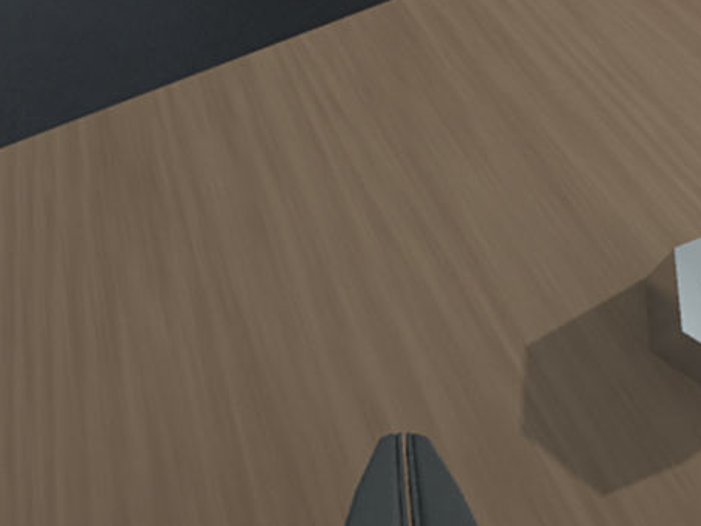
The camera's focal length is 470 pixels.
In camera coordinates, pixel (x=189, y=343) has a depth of 15.1 cm.
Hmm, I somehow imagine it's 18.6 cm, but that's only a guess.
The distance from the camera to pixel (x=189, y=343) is 15.1 cm.
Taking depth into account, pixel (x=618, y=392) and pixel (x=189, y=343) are 12.5 cm apart.
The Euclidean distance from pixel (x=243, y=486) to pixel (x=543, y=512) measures 7.7 cm.
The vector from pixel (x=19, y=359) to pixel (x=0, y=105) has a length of 136.5 cm.
